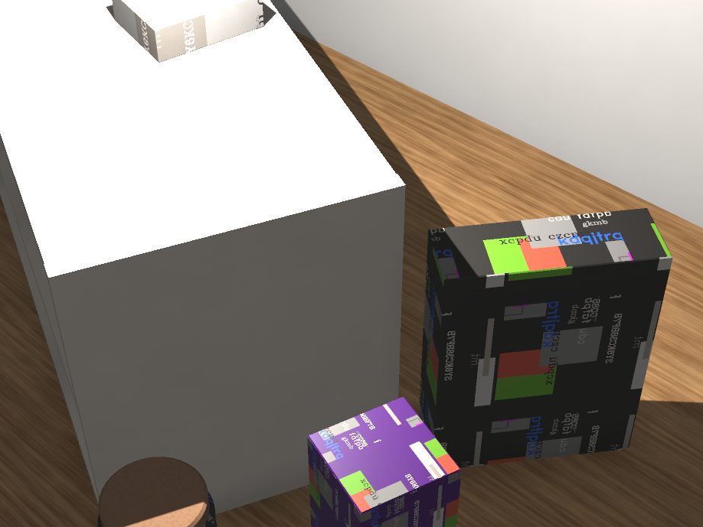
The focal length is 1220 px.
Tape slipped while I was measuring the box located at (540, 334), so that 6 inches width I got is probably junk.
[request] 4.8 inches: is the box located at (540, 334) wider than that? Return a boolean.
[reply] true
